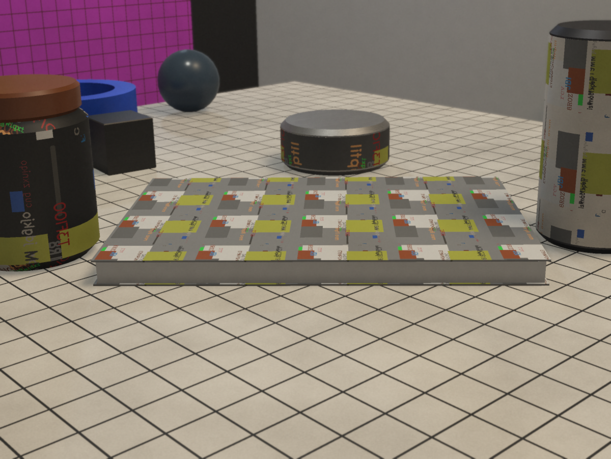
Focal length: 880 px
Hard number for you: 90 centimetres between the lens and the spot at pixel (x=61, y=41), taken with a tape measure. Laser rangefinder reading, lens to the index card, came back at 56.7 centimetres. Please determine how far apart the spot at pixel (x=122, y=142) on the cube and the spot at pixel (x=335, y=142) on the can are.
13.1 centimetres

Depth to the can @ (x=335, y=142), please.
52.6 centimetres

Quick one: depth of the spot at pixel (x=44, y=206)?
38.1 centimetres

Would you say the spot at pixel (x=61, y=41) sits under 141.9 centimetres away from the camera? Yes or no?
yes

